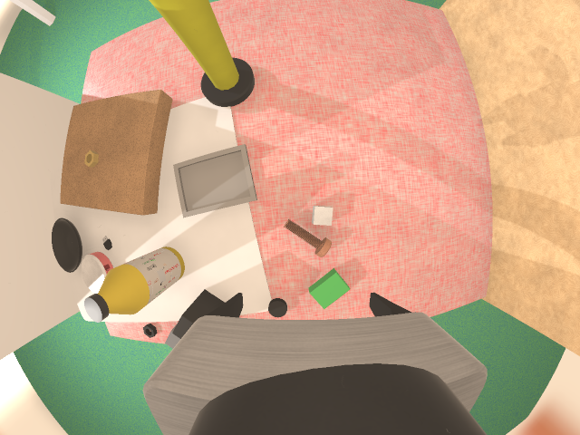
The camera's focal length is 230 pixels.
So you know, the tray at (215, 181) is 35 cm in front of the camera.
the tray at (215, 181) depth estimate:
35 cm.
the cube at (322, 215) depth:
33 cm.
